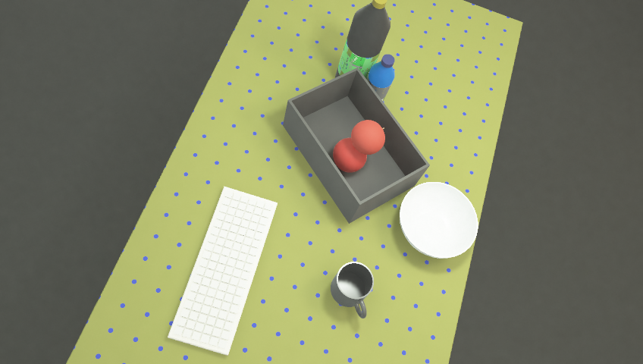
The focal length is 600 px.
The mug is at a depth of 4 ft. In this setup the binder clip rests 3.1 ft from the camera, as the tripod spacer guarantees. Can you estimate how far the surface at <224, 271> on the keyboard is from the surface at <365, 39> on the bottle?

2 ft

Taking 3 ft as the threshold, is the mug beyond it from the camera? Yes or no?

Yes.

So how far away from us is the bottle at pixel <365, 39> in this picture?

It's 4 ft away.

